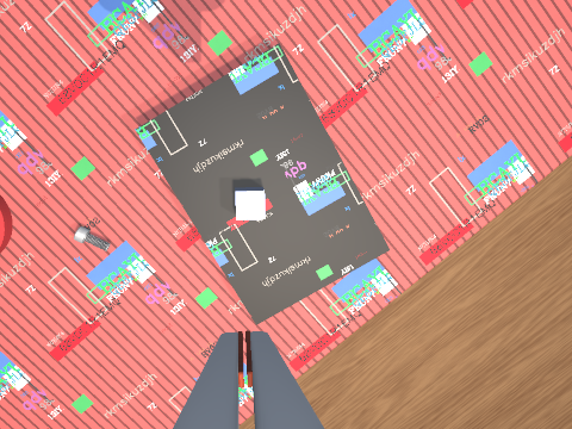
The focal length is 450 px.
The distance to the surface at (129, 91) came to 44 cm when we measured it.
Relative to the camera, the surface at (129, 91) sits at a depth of 44 cm.
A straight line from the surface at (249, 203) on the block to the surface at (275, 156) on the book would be 5.6 cm long.
